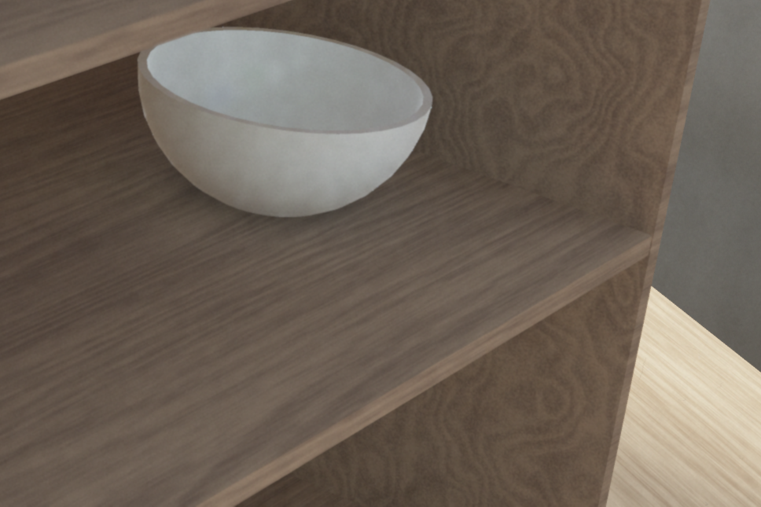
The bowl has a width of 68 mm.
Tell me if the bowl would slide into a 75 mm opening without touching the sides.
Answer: yes
